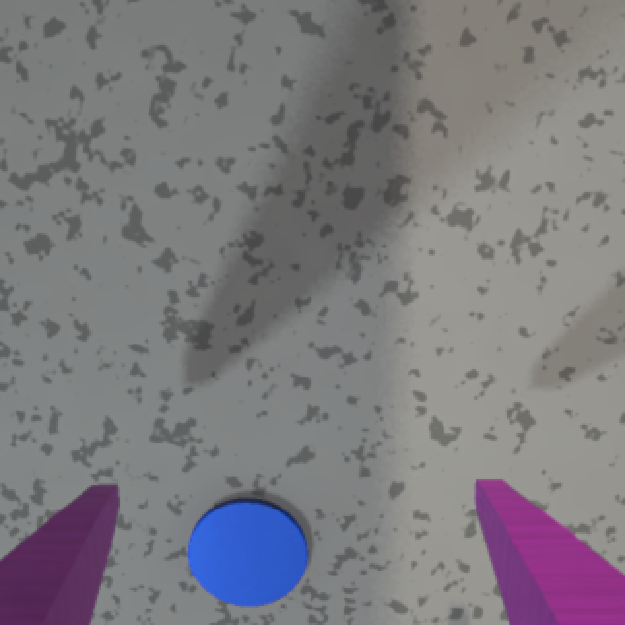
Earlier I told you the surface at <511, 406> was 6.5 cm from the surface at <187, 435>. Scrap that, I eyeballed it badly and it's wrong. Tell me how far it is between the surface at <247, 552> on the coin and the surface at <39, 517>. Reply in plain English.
roughly 3.9 cm
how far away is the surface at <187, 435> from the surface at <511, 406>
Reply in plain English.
approx 5.8 cm
